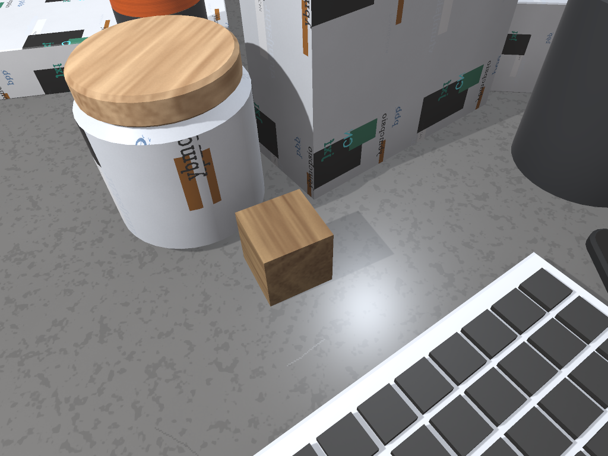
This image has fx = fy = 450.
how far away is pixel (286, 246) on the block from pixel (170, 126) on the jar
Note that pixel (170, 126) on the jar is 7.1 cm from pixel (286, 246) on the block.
7.1 cm
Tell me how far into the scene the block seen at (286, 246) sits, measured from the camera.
20.2 cm
